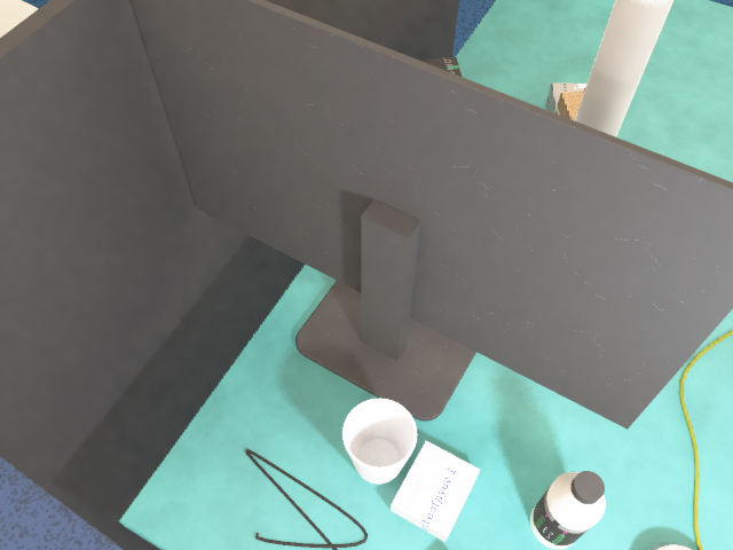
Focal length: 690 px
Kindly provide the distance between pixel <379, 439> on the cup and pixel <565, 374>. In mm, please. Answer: 242 millimeters
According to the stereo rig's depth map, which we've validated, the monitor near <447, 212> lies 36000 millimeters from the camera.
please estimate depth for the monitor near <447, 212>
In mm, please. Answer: I think there's been a mix-up: it looks like 659 millimeters, not 36000 millimeters.
